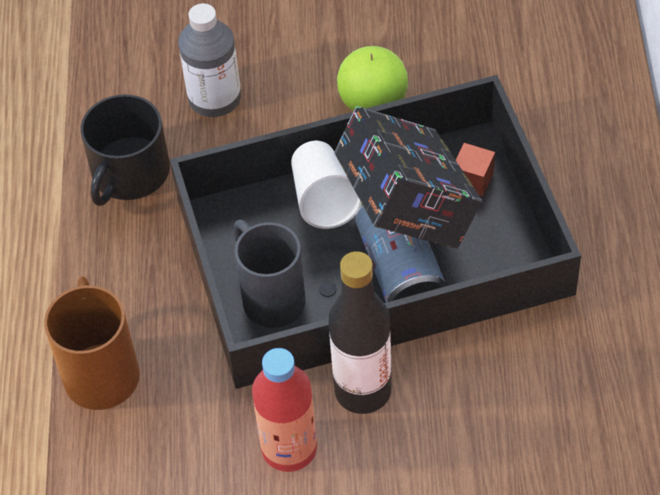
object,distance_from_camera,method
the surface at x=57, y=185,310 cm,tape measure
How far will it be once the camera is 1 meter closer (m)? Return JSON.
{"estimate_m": 2.1}
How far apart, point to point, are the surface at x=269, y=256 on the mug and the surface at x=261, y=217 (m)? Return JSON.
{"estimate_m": 0.09}
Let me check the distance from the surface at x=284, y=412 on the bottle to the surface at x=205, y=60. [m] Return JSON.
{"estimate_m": 0.48}
